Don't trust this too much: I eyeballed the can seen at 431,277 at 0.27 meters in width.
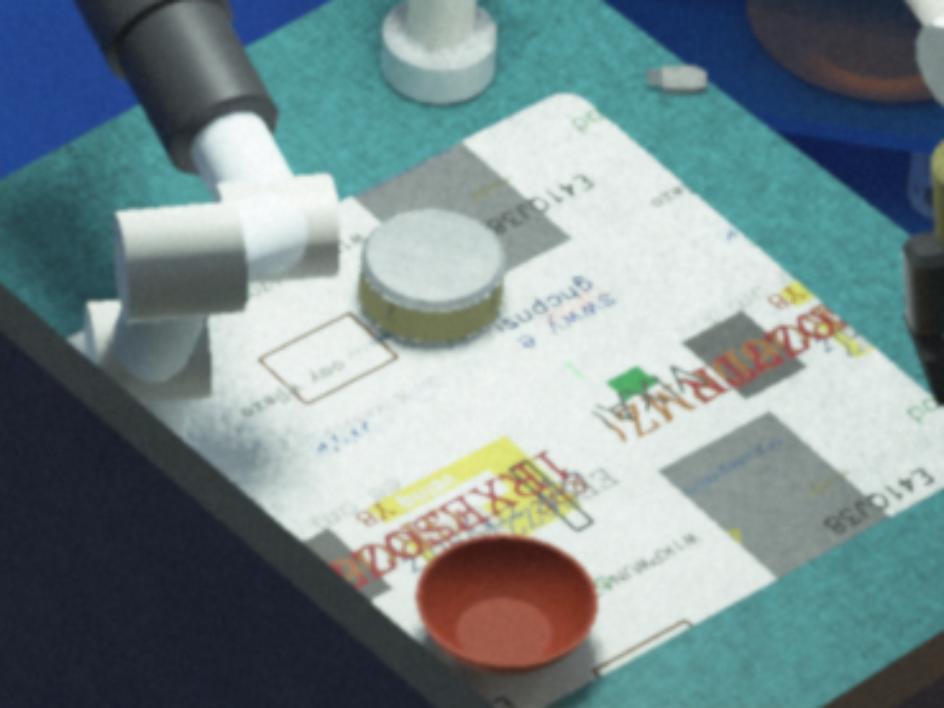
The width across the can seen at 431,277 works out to 0.08 meters.
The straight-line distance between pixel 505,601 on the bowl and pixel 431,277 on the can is 0.24 meters.
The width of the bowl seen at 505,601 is 0.1 meters.
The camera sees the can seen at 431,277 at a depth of 3.99 meters.
